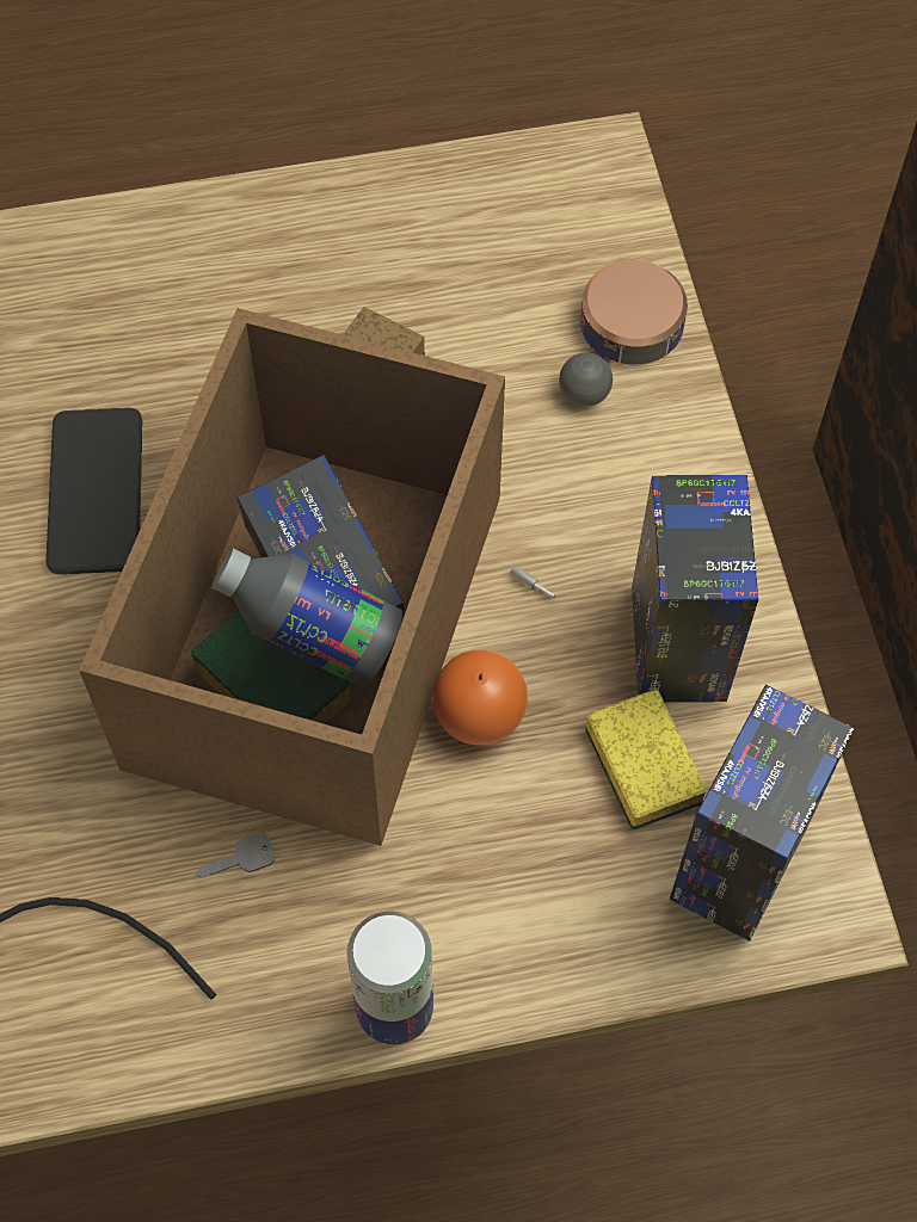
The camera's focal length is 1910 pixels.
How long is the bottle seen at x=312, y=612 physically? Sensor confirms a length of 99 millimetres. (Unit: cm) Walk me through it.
Physical size ≈ 9.9 cm (your figure)
No estimate is needed, so the answer is 9.9 cm.
